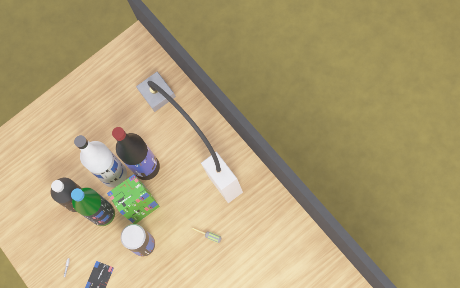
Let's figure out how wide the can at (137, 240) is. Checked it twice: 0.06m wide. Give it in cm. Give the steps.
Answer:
True size = 6.0 cm, as given
No estimate is needed, so the answer is 6.0 cm.
